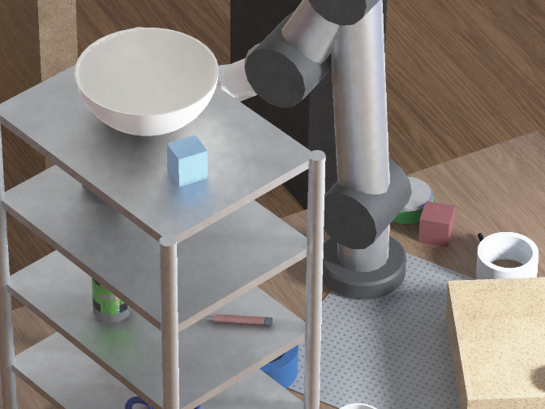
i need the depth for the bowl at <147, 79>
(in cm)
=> ~413 centimetres
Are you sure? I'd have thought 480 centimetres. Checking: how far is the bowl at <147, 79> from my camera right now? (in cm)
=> ~413 centimetres
